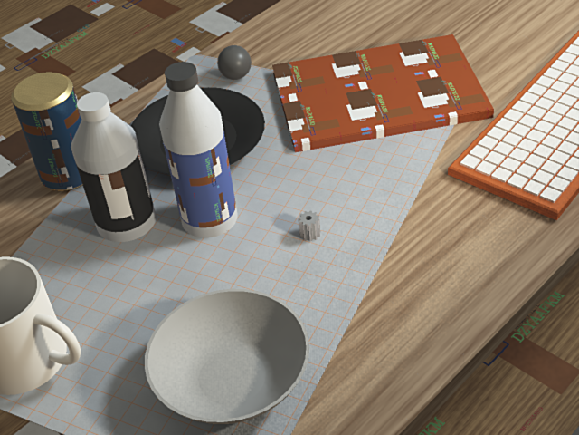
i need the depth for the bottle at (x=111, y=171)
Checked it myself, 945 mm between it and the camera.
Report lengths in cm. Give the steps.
Depth = 94.5 cm (given)
No estimate is needed, so the answer is 94.5 cm.
